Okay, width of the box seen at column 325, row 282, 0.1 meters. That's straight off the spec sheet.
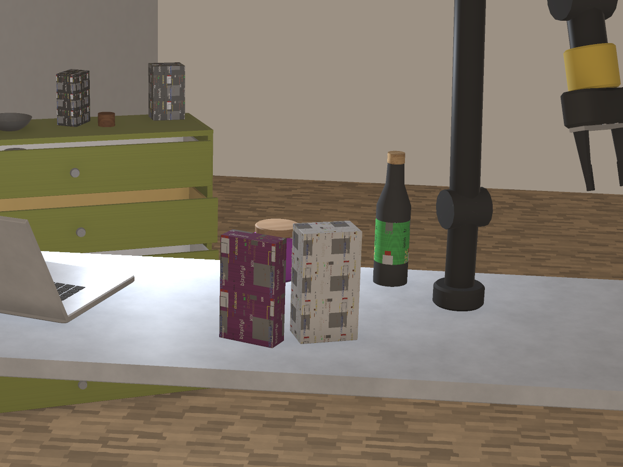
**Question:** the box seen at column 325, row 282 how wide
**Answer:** 0.1 meters wide.

